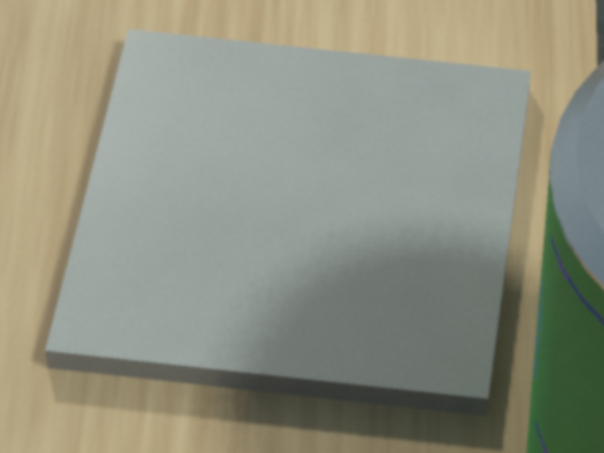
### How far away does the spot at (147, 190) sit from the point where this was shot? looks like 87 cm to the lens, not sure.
The depth of the spot at (147, 190) is 59.5 cm.

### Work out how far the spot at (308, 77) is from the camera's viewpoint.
Relative to the camera, the spot at (308, 77) sits at a depth of 61.4 cm.

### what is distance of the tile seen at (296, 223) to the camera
Seen from the camera, the tile seen at (296, 223) lies at a depth of 58.9 cm.

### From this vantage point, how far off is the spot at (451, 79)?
In camera coordinates, the spot at (451, 79) has a depth of 61.3 cm.

